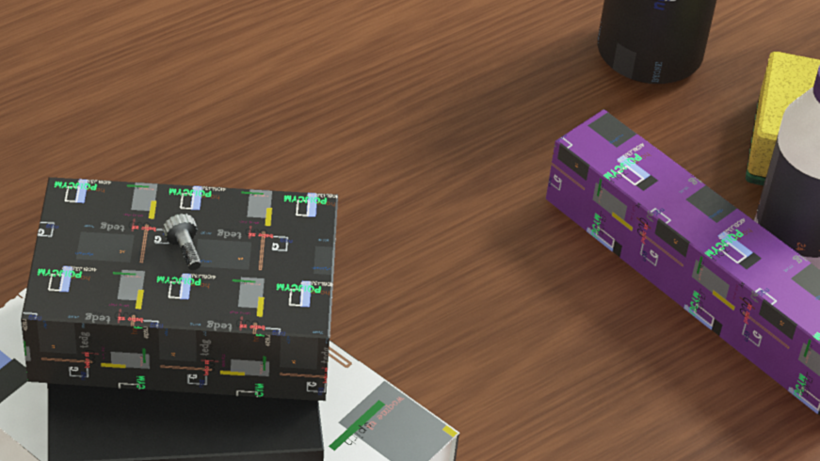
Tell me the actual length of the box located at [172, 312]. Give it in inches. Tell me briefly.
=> 5.1 inches end to end.
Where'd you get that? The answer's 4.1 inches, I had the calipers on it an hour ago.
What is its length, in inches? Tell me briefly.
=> I'll go with the given 4.1 inches.
